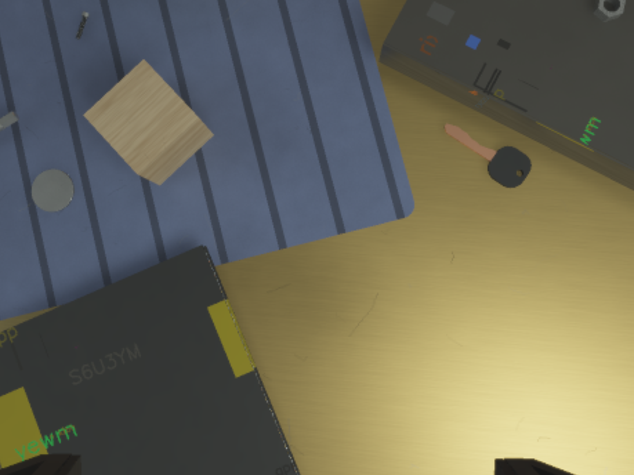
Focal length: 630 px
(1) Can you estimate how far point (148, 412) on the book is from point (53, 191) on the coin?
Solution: About 5.5 in
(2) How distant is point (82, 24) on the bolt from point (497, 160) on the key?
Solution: About 10.2 in
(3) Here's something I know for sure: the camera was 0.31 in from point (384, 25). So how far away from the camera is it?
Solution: About 14.7 in, going by the photo. Is 0.31 in a typo?
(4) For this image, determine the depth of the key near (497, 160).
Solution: About 14.3 in
